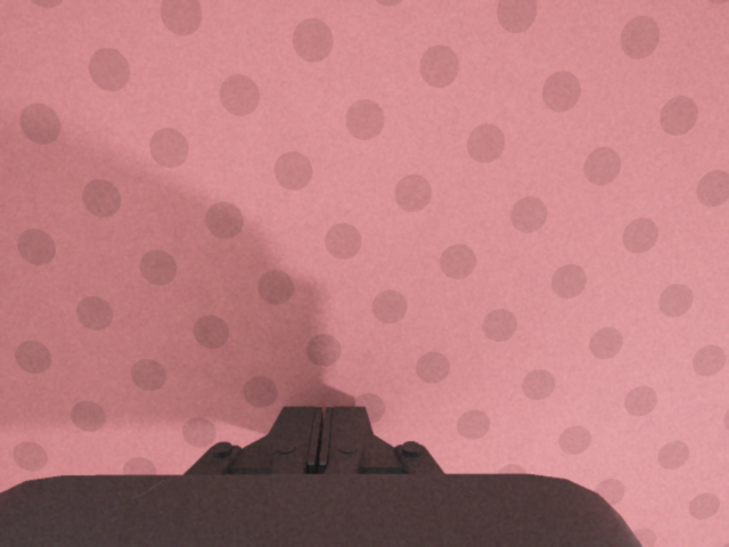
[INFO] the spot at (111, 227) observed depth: 132 millimetres
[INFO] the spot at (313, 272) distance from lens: 136 millimetres
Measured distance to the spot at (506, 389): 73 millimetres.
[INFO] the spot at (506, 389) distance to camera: 73 millimetres
